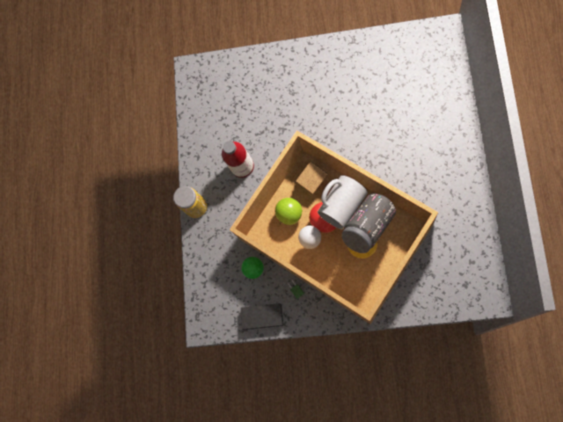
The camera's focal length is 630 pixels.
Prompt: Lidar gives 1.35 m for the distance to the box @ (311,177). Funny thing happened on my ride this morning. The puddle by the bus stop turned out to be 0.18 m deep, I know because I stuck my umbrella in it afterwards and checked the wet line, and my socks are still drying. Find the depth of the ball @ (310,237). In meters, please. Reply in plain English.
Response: The camera sees the ball @ (310,237) at a depth of 1.29 m.

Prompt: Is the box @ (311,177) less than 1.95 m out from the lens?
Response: Yes.

